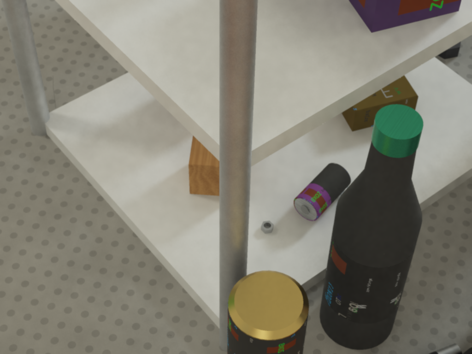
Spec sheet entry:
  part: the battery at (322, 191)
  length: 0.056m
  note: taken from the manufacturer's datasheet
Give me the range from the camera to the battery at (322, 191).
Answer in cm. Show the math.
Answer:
Actual span = 5.6 cm (as stated)
Edge pixels: (300, 214), (345, 168)
Span in the image = √((345 - 300)² + (214 - 168)²) = 64 px
Focal length ≈ 920 px
Distance = focal length · actual span / span in the image = 920 · 5.6 / 64 = 80.5 cm
